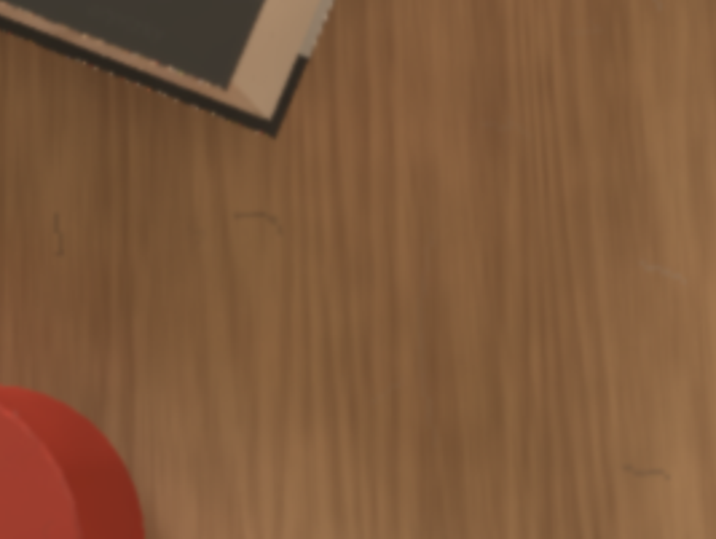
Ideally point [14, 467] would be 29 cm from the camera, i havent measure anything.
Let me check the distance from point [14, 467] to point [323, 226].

5.1 cm

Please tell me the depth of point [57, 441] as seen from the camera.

19.5 cm

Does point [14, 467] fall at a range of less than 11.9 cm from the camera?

nope

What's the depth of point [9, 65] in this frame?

22.3 cm

